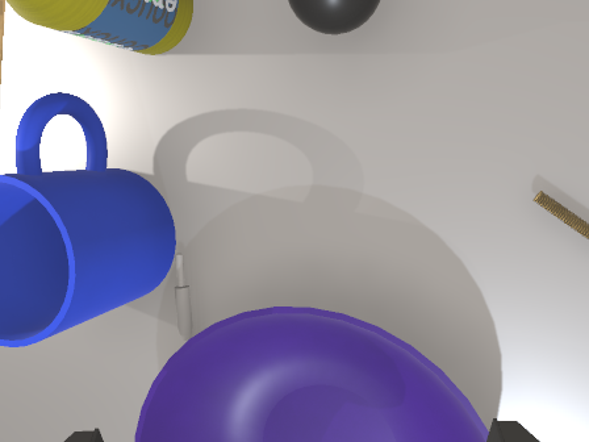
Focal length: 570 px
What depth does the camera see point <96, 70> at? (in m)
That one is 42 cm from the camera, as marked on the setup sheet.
0.42 m
